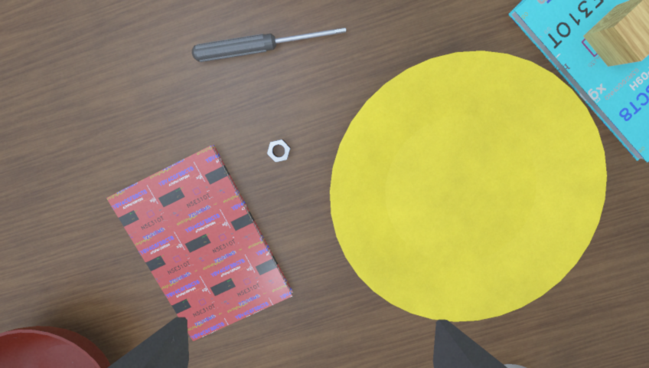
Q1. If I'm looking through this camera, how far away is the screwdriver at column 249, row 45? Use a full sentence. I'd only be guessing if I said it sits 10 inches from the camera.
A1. The distance between the lens and the screwdriver at column 249, row 45 is 13.3 inches.

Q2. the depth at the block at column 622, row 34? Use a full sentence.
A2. Measured from the camera, the block at column 622, row 34 is 11.9 inches away.

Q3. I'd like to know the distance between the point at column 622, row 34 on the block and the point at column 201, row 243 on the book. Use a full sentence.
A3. Going straight from the point at column 622, row 34 on the block to the point at column 201, row 243 on the book covers 16.2 inches.

